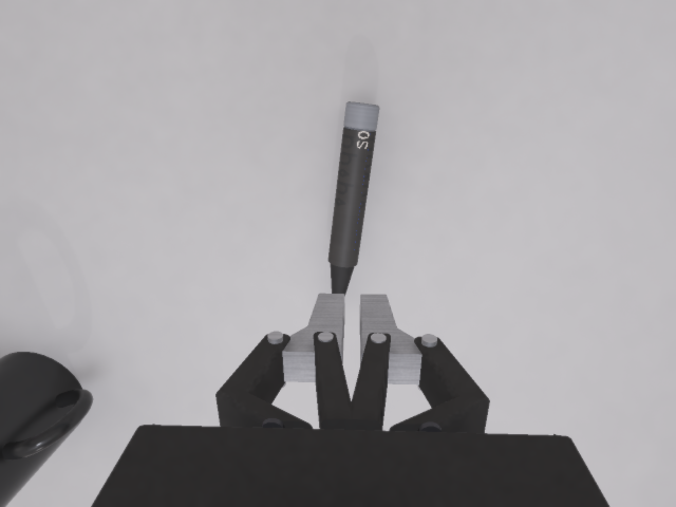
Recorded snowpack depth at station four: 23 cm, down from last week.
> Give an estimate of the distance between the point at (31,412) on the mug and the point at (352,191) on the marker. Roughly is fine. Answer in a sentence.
The segment joining the point at (31,412) on the mug and the point at (352,191) on the marker has a length of 26 cm.
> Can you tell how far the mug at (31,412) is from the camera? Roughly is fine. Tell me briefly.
The mug at (31,412) sits 29 cm from the camera.
